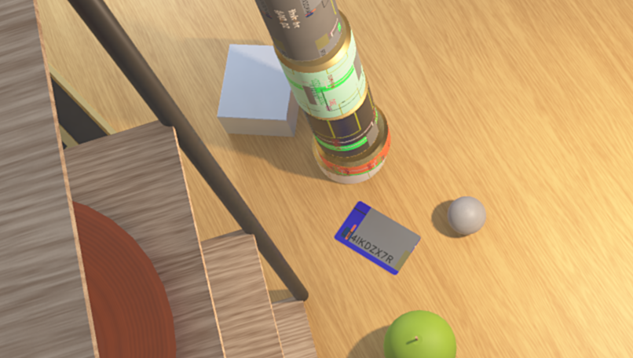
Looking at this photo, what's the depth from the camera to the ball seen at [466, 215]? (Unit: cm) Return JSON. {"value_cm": 113.6}
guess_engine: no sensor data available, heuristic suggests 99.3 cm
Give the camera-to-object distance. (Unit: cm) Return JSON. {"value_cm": 113.6}
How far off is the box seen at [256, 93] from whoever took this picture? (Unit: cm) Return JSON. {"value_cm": 122.5}
